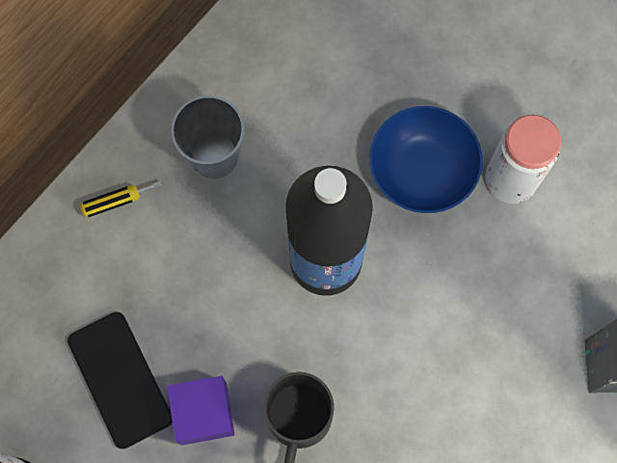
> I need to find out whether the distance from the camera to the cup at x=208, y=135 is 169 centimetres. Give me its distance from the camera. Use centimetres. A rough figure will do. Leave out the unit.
135
